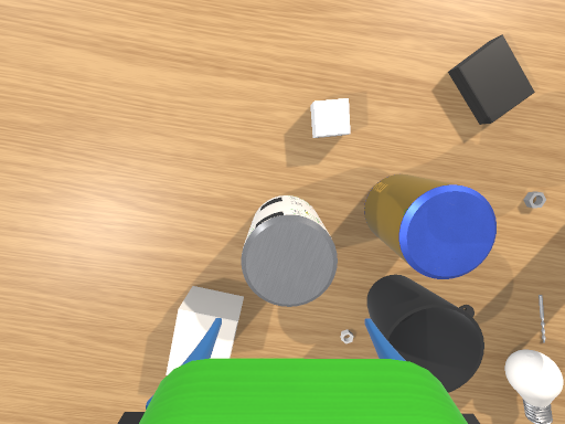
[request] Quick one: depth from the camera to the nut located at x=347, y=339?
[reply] 37.6 centimetres.
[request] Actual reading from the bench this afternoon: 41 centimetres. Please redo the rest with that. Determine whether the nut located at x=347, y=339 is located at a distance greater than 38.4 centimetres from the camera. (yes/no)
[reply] Yes.
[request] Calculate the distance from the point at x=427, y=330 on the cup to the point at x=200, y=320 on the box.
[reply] 25.7 centimetres.
